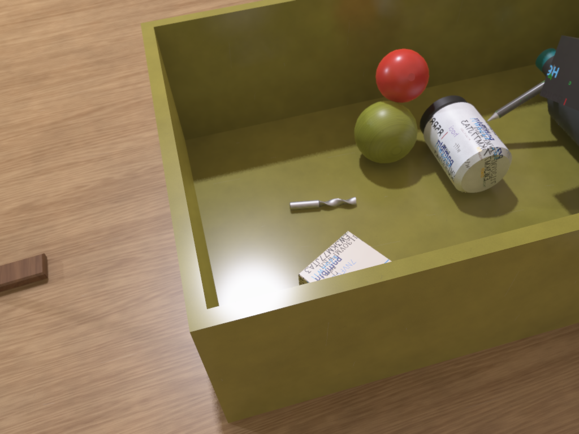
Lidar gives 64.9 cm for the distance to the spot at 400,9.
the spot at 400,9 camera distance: 64.9 cm
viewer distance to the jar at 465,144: 58.2 cm
